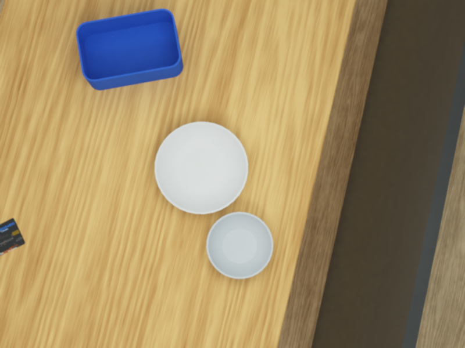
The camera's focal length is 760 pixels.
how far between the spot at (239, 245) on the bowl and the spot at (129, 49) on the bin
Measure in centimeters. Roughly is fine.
They're about 43 centimeters apart.
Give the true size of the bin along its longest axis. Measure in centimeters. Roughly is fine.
It's about 19 centimeters long.
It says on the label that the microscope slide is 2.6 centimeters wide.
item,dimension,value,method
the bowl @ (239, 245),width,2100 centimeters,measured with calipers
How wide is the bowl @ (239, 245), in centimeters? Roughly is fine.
That 2100 centimeters doesn't fit this picture. I'd estimate 12 centimeters.
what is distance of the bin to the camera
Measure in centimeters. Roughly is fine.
It's 146 centimeters away.
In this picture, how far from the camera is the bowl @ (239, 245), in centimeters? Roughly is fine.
141 centimeters or so.
